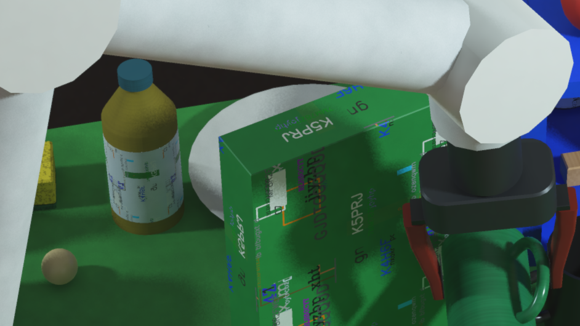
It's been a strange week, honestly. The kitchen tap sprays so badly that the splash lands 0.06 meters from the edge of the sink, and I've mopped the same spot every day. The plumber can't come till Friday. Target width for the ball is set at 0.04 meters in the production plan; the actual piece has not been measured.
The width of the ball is 0.03 meters.
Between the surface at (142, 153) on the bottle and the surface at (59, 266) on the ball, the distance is 0.12 meters.
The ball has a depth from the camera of 2.07 meters.
